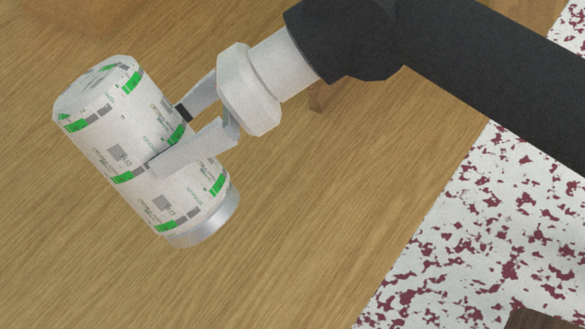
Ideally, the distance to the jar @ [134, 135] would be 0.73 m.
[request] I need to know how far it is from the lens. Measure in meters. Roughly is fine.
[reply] 0.75 m.
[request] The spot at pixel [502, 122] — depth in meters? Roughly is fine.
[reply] 0.64 m.
